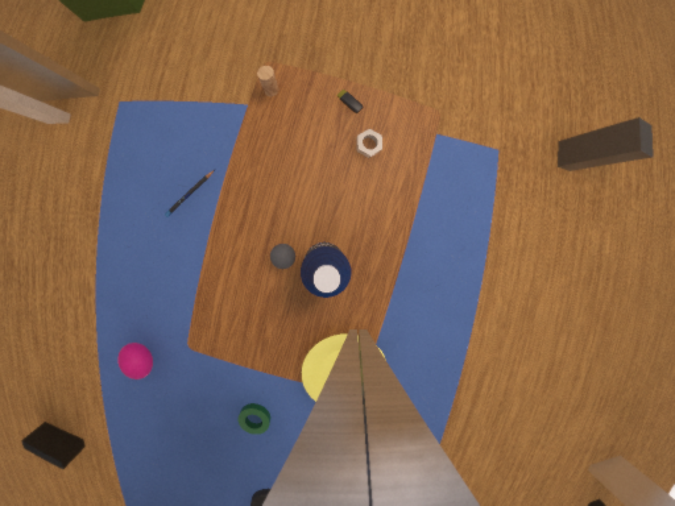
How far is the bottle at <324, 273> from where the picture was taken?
14.8 inches.
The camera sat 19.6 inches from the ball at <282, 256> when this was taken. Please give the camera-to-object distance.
19.6 inches.
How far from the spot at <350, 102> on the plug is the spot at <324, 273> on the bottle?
11.9 inches.
